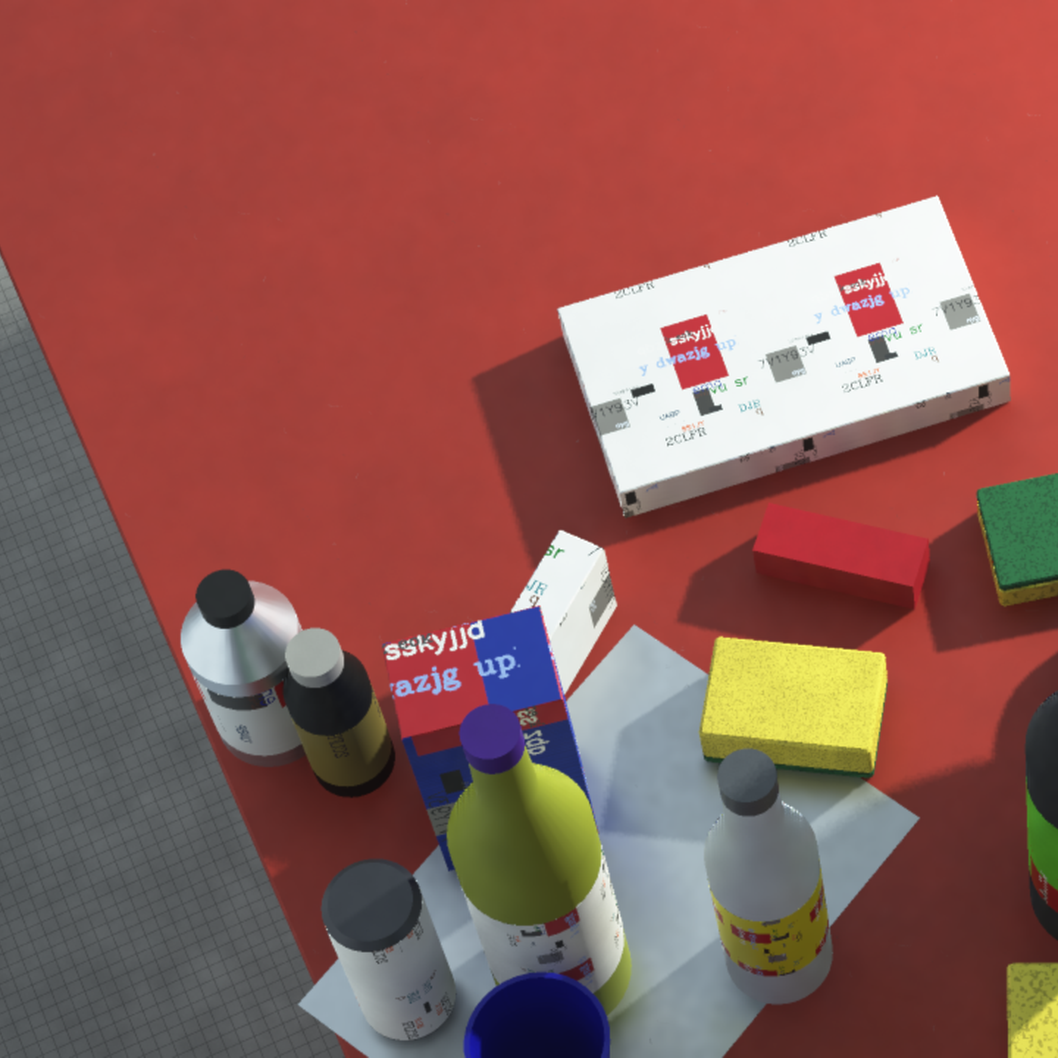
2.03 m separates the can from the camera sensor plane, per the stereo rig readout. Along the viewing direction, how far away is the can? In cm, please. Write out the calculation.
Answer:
Depth ≈ 203.0 cm, as given
There's nothing to calculate: the depth is 203.0 cm.
